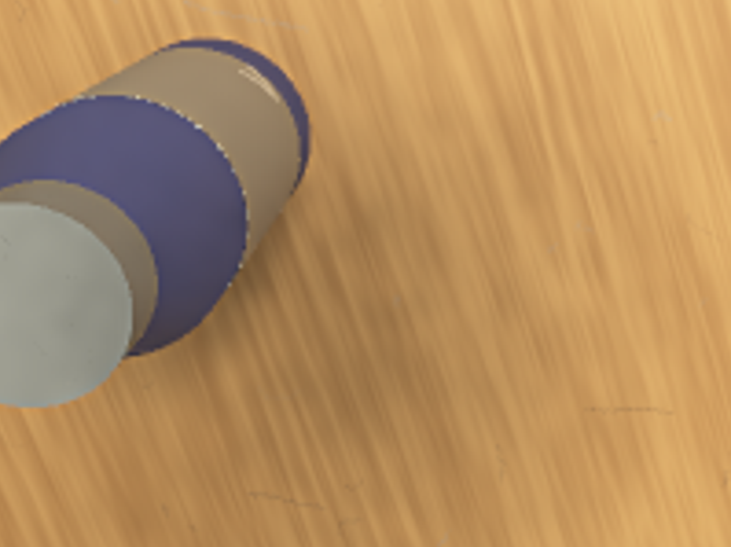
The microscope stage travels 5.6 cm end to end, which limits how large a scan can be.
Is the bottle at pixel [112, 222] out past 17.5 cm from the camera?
Yes.

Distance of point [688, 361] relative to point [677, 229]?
3.2 cm.

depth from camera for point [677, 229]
31 cm.

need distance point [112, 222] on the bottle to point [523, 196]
12.6 cm.

